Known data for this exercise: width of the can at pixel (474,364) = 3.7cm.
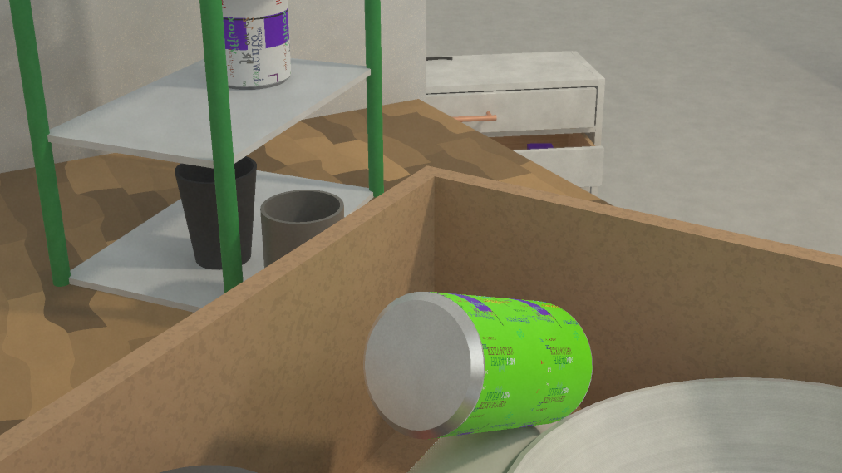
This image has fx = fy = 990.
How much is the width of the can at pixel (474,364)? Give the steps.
Physical span = 3.7 cm (from the question)
Answer: 3.7 cm
